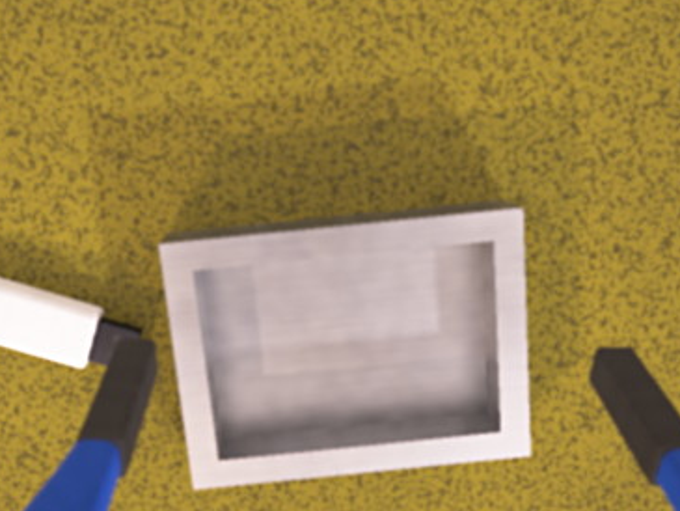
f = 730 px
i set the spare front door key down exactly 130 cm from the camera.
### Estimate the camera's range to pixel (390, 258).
19.8 cm or so.

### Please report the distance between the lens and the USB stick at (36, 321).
I'd estimate 18.9 cm.

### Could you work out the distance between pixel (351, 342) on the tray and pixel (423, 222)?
About 4.2 cm.

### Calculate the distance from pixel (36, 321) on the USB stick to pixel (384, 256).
About 9.5 cm.

